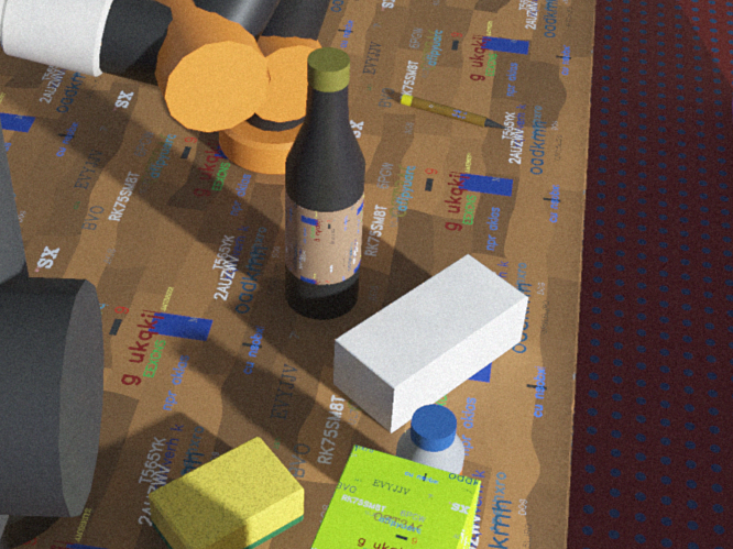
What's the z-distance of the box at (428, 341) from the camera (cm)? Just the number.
98.8
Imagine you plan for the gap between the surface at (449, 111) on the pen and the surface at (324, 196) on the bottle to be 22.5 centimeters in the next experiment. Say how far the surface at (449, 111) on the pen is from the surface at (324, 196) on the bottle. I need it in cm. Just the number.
31.7
